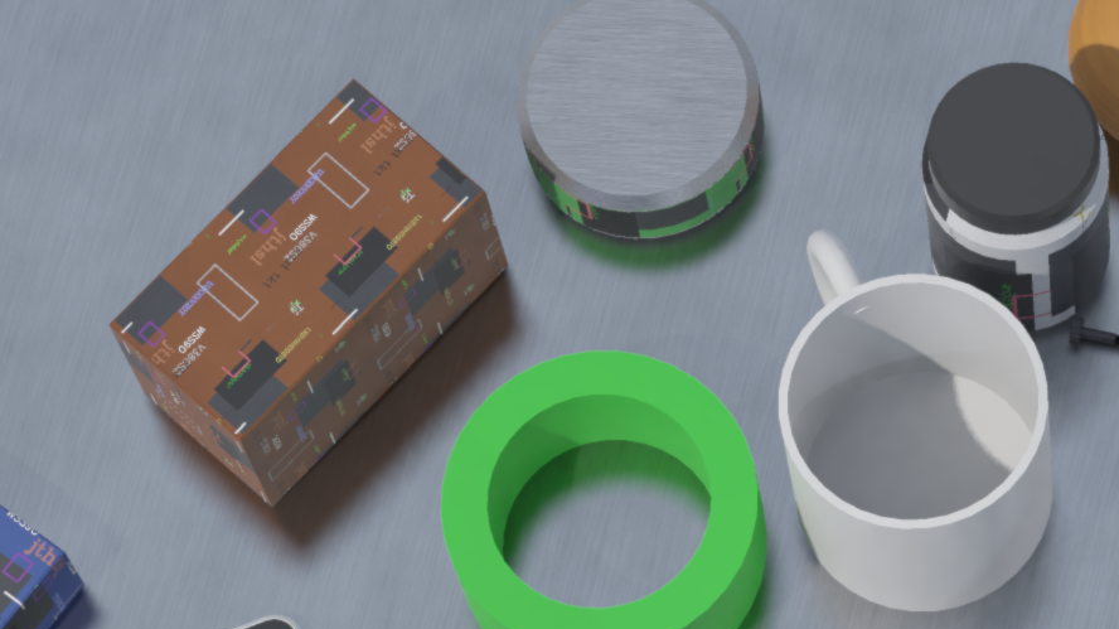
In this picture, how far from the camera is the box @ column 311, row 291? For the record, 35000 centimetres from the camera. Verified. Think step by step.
35000 centimetres can't be right, so I'll go by the picture.
Actual span ≈ 13.1 cm
Edge pixels: (181, 425), (443, 156)
Span in pixels = √((443 - 181)² + (425 - 156)²) = 376 px
Focal length ≈ 5560 px
Depth = focal length · actual span / span in pixels = 5560 · 13.1 / 376 = 193.7 cm
